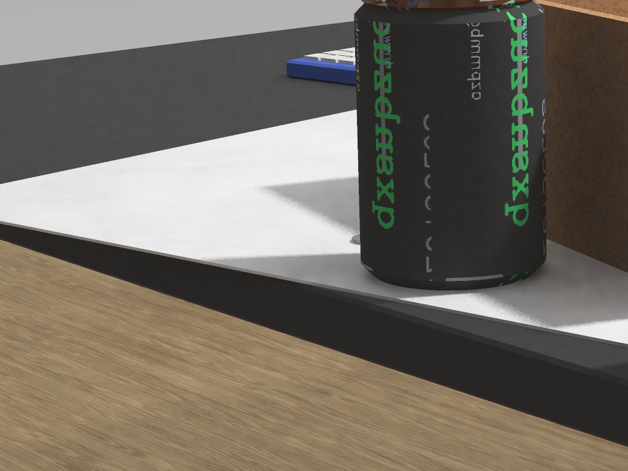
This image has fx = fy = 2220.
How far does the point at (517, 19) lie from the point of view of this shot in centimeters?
101.4
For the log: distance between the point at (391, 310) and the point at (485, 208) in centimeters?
6.5
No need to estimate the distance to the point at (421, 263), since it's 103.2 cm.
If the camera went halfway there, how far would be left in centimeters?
51.6
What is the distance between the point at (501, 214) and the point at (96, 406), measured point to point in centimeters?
222.7
